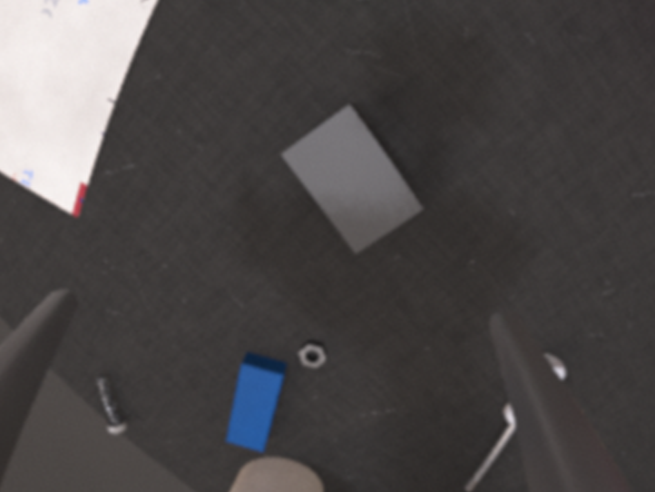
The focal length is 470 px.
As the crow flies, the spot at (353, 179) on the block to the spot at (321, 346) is 101 millimetres.
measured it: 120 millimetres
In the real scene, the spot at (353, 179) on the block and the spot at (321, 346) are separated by 120 millimetres, point to point.
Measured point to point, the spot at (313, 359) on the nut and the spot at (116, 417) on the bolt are 171 millimetres apart.
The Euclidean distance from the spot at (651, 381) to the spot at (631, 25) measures 257 millimetres.
